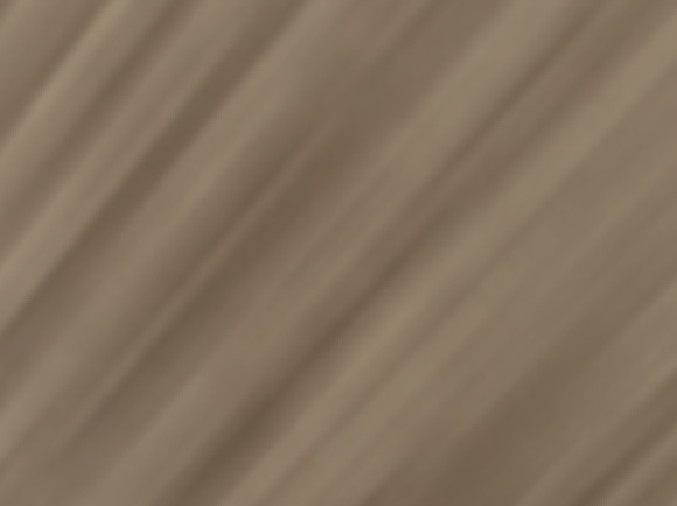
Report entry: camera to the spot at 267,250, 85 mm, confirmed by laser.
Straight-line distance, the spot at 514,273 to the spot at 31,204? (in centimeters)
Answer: The spot at 514,273 and the spot at 31,204 are 3.9 cm apart.
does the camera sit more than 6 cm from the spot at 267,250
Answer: yes
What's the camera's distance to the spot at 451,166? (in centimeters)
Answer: The distance from the camera to the spot at 451,166 is 8.4 cm.
